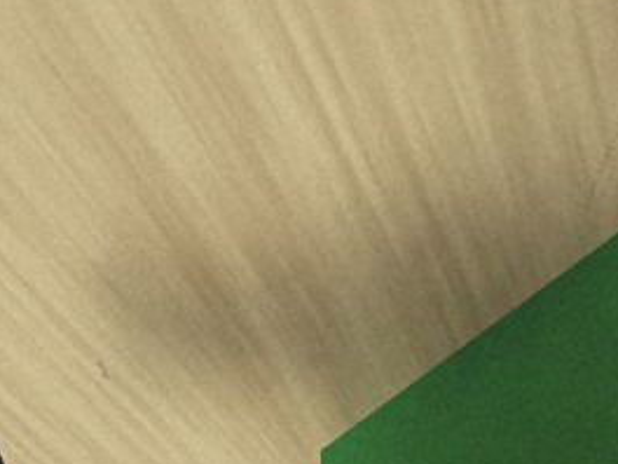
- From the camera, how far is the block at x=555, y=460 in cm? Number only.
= 12.1
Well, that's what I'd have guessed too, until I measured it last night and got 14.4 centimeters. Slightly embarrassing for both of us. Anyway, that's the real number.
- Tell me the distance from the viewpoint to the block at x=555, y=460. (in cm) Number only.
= 14.4
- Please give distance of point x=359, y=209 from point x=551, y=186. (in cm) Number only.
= 3.6
